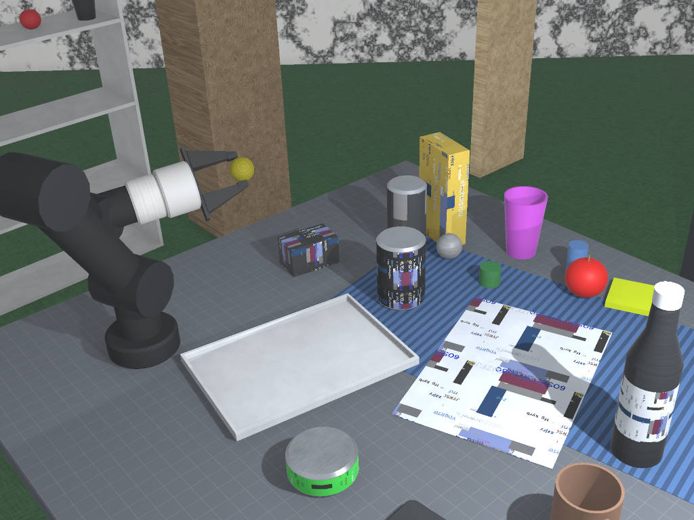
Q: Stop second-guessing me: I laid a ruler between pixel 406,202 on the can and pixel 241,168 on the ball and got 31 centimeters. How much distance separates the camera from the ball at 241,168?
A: That's 146.6 centimeters.
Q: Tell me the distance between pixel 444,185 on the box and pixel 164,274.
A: I get 55.5 centimeters.
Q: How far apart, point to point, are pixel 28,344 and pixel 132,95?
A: I get 178.5 centimeters.
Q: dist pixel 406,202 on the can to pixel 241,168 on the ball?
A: It's 31 centimeters, as stated.
